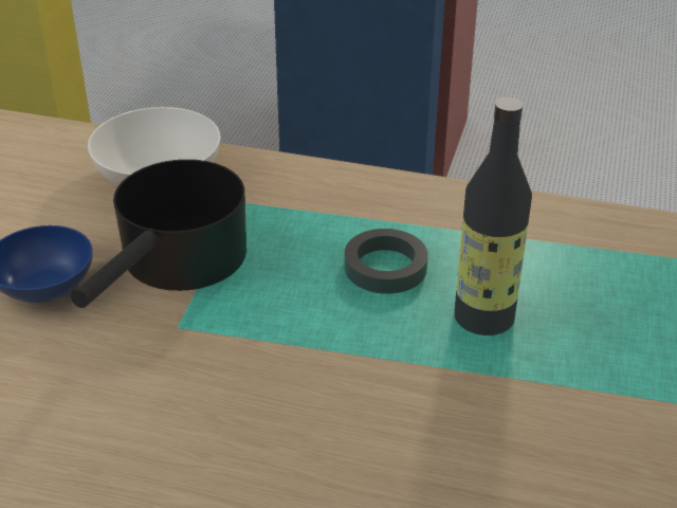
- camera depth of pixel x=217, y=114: 352.5cm
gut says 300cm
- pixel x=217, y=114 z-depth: 352.5cm
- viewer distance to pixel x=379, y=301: 131.5cm
